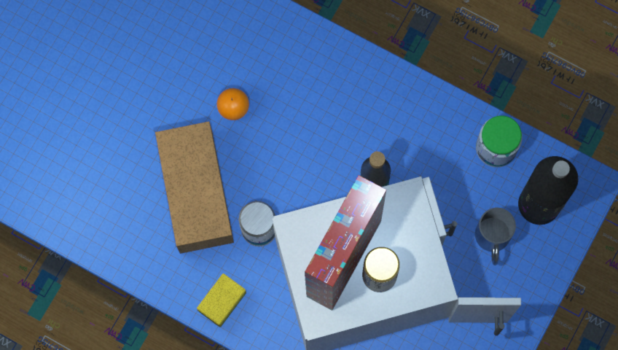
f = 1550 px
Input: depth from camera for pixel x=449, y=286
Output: 2.92m
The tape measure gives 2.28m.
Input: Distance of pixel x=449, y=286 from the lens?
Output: 2.28m
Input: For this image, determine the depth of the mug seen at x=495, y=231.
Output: 2.49m
